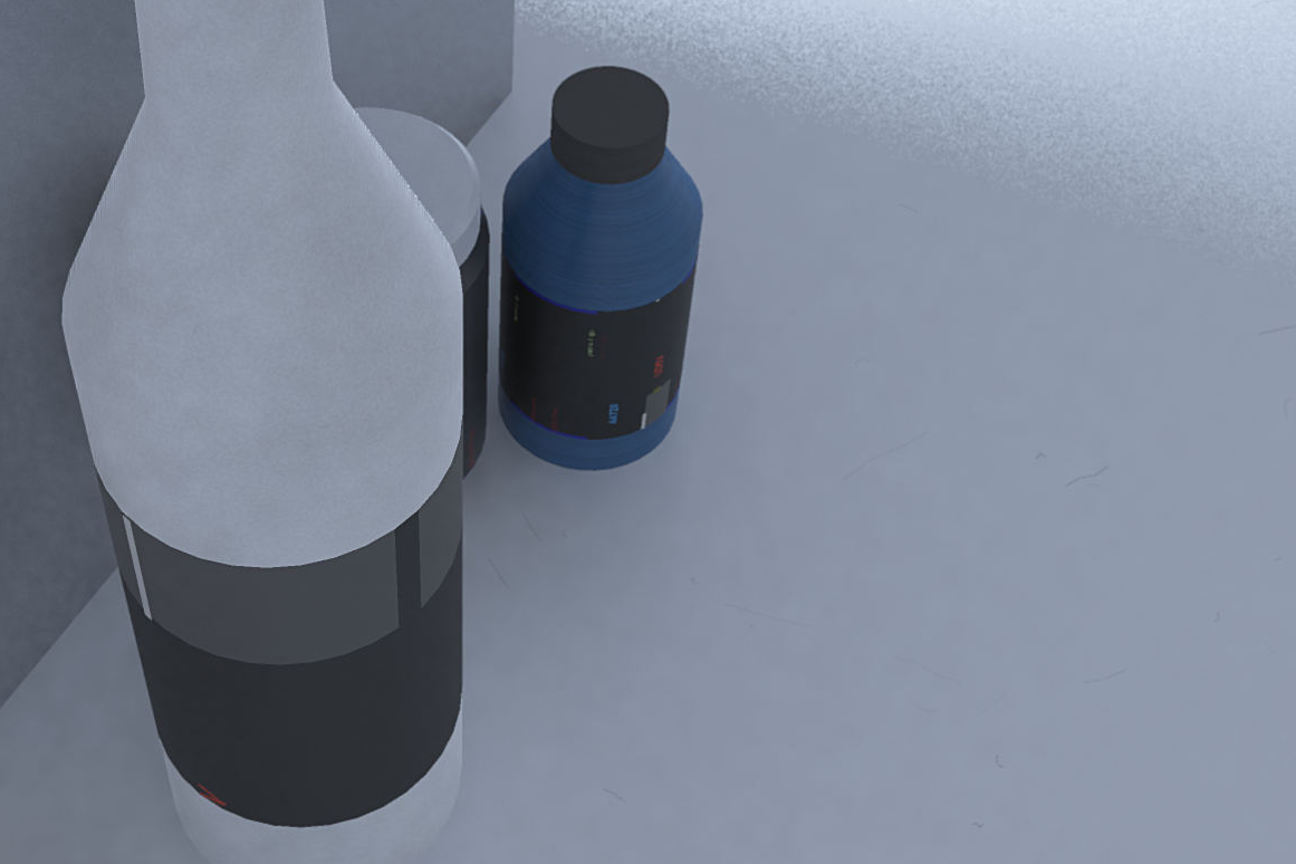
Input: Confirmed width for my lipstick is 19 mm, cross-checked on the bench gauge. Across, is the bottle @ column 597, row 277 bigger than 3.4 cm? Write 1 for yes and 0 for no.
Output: 1
